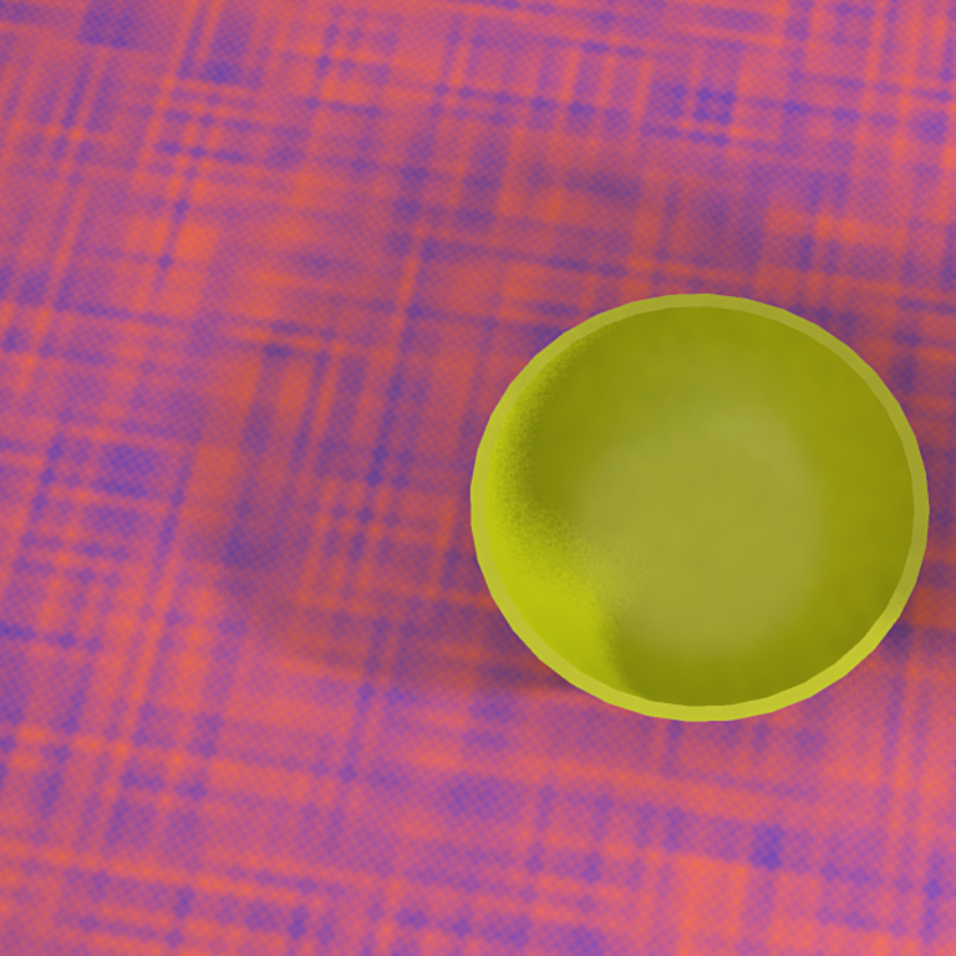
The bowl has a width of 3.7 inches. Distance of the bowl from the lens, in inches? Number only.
16.3
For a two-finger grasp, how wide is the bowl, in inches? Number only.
3.7
